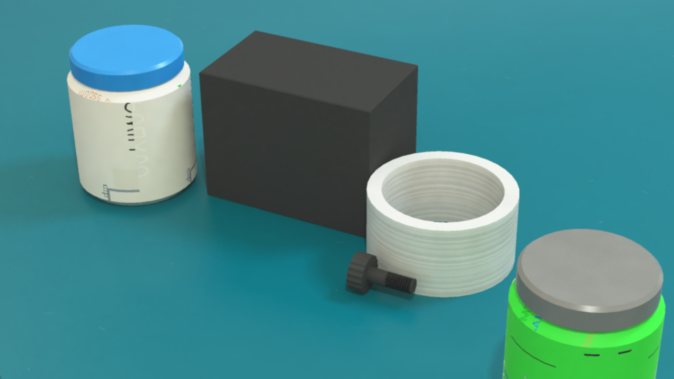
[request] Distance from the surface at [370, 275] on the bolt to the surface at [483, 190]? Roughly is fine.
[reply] 10 cm.
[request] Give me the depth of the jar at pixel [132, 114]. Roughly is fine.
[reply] 87 cm.
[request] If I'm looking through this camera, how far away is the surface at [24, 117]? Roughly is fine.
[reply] 102 cm.
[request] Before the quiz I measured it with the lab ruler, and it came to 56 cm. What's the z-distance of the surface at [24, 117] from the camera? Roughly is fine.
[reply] 56 cm.
